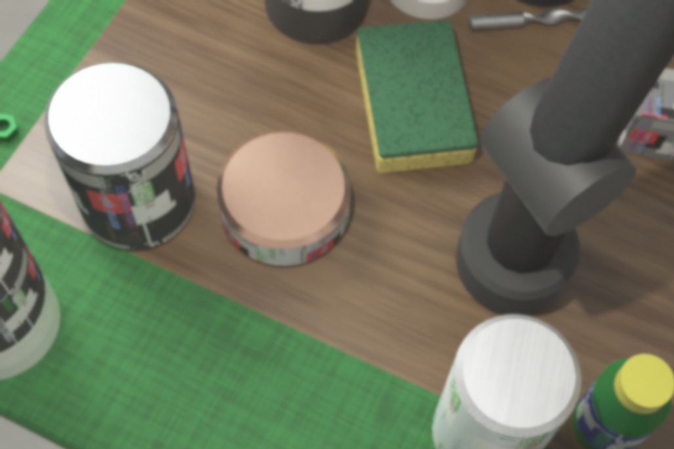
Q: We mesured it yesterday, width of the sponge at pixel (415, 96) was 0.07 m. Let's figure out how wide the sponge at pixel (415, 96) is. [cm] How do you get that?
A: Actual span = 7.0 cm, as given
Answer: 7.0 cm
